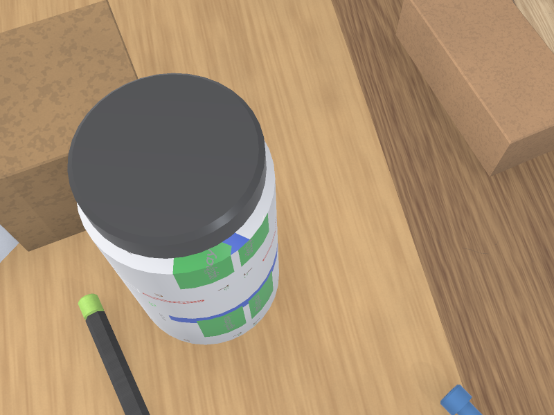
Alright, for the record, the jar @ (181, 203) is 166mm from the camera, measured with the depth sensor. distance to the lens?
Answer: 166mm.
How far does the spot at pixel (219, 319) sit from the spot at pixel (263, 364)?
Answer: ~41mm.
